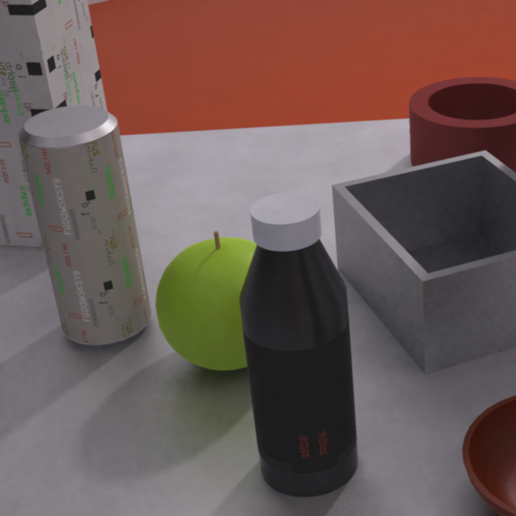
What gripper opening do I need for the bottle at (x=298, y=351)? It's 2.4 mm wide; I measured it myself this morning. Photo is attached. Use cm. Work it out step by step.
2.4 mm can't be right, so I'll go by the picture.
Distance from the camera ~ 47.5 cm
Edges: (245, 350), (350, 339)
Size in the image = sqrt((350 - 245)**2 + (350 - 339)**2) = 106 px
Focal length ~ 1050 px
Actual size = distance from the camera * size in the image / focal length = 47.5 * 106 / 1050 = 4.8 cm
